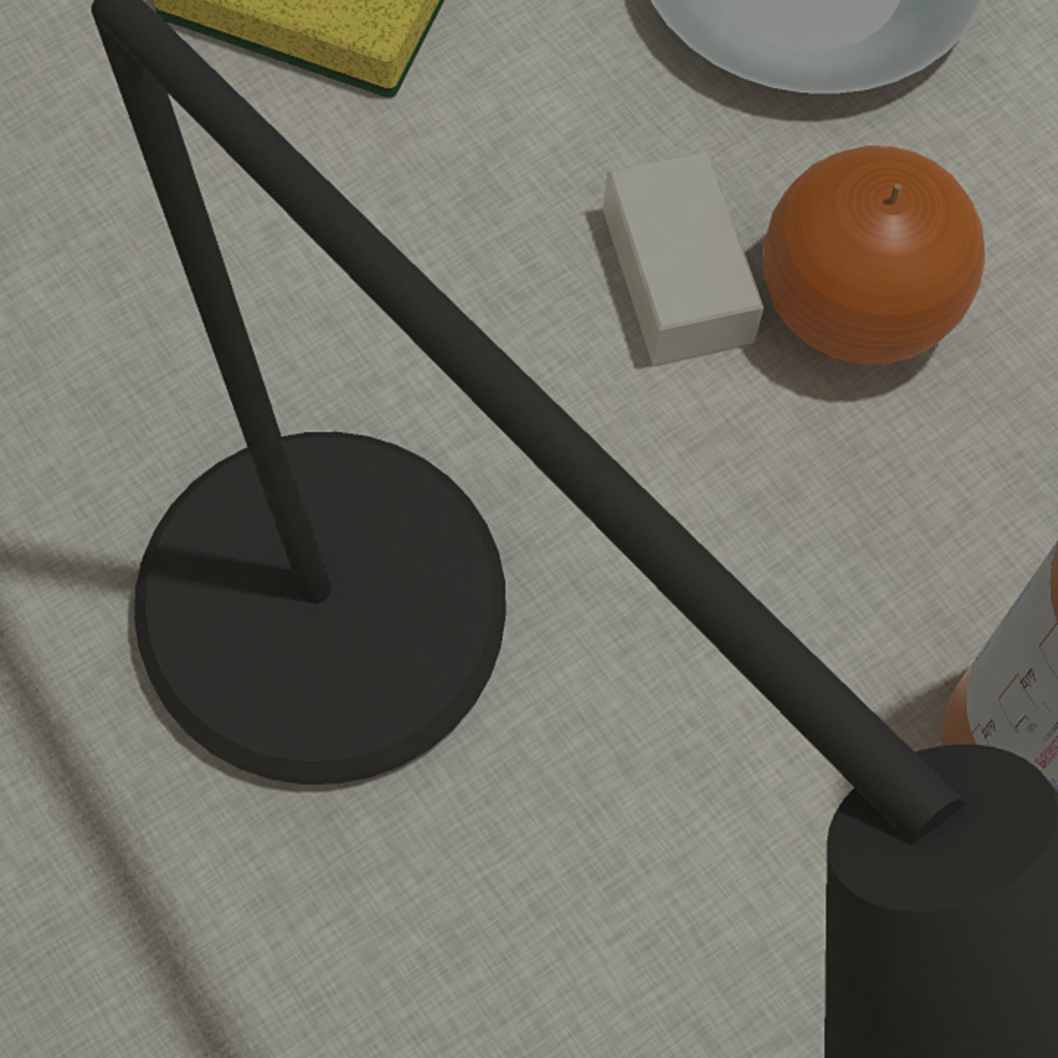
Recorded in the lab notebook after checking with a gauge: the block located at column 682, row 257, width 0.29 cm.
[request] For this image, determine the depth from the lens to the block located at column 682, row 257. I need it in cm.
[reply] 79.9 cm
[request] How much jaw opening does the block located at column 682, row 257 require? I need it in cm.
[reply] Roughly 4.7 cm. The 0.29 cm figure must have the wrong number or unit.
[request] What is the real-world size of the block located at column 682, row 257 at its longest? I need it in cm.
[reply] 8 cm
